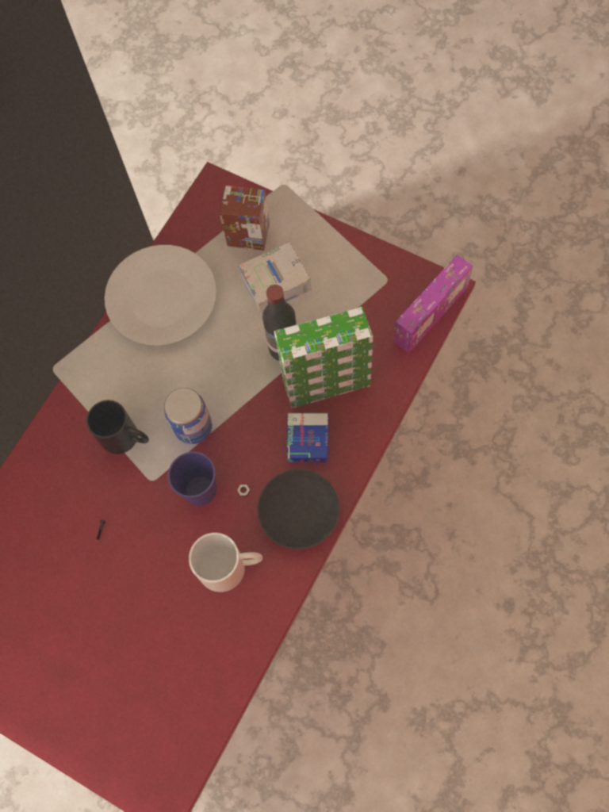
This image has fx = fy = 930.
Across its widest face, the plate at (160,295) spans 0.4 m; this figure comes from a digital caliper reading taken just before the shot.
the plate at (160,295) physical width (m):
0.4
